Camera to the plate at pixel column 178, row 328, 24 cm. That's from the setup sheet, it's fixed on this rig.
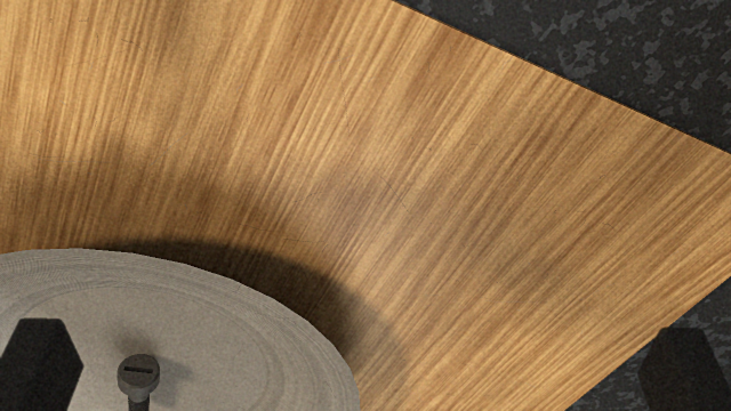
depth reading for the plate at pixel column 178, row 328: 24 cm
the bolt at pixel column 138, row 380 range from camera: 24.1 cm
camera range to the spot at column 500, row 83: 17.8 cm
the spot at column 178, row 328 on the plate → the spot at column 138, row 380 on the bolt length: 2.4 cm
